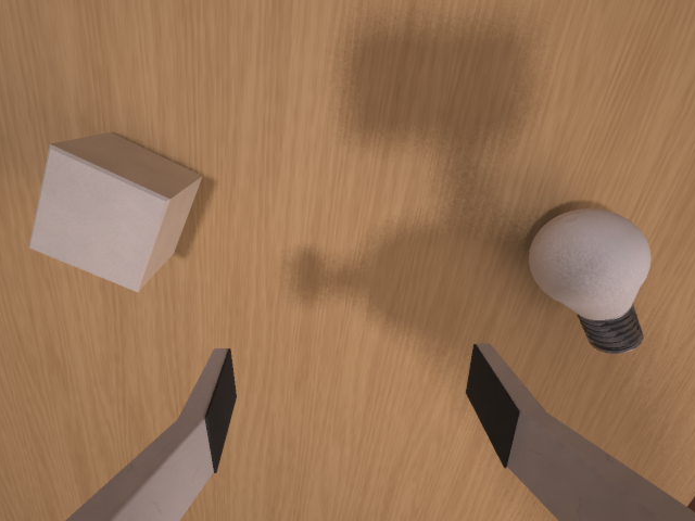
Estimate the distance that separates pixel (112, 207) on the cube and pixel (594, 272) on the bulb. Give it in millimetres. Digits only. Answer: 215
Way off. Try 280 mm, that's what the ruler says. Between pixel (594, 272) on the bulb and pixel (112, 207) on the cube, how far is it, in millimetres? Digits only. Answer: 280
